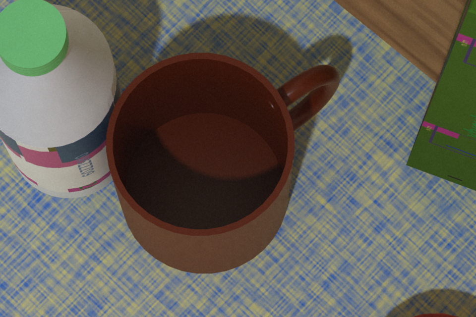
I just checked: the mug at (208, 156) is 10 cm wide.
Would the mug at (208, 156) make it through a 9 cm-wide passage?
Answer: no
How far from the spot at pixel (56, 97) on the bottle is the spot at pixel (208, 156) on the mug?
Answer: 18.7 cm
